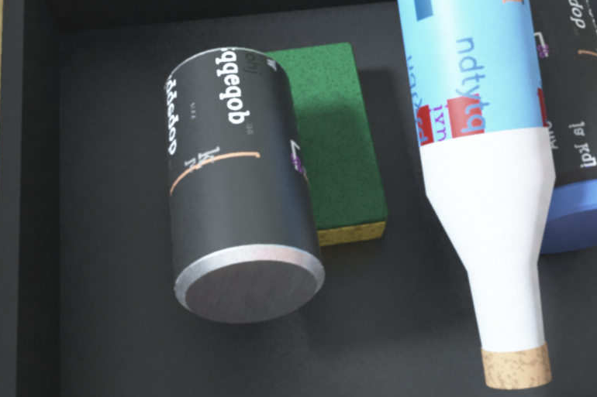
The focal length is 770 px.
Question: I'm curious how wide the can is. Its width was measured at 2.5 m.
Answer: About 2.5 inches, going by the photo. Is 2.5 m a typo?

